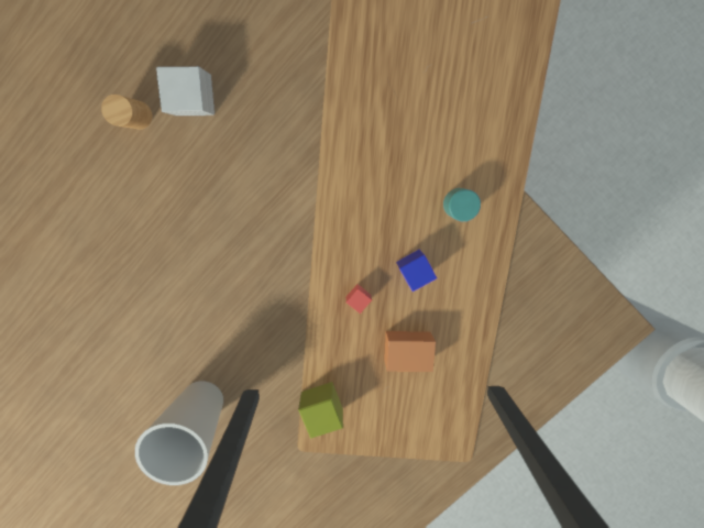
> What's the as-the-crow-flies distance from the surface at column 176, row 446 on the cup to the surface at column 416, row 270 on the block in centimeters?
30.2 centimetres
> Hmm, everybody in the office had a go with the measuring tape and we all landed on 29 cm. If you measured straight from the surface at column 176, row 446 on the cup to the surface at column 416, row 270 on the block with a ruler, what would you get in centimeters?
29 centimetres
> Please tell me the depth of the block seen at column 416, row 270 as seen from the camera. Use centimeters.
39.4 centimetres
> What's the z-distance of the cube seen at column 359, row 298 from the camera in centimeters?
40.9 centimetres
